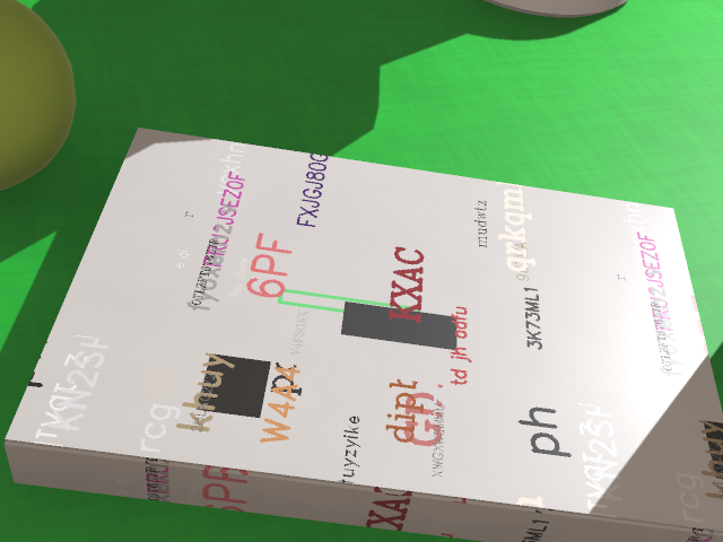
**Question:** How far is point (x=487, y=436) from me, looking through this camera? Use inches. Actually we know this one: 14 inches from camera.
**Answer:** 14 inches

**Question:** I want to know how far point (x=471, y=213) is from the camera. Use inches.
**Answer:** 17.6 inches

